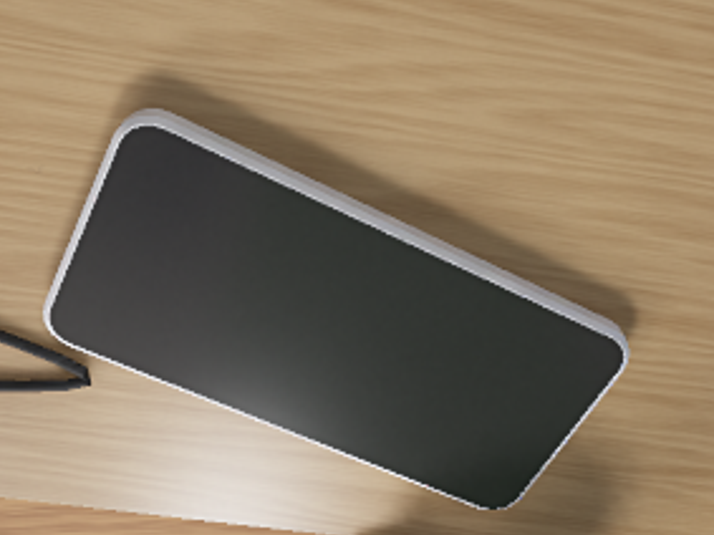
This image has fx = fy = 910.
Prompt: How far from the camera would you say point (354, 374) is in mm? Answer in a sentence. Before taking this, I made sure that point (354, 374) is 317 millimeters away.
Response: Along the camera's viewing axis, point (354, 374) is 317 millimetres out.

